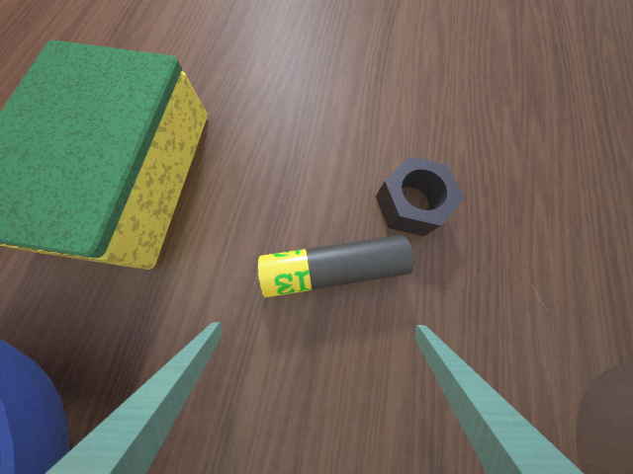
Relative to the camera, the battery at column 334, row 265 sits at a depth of 9.5 cm.
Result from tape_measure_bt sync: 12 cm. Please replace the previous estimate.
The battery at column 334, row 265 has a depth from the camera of 12 cm.
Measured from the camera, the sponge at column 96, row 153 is 11.2 cm away.
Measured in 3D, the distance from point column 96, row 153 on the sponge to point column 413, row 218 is 16.5 cm.
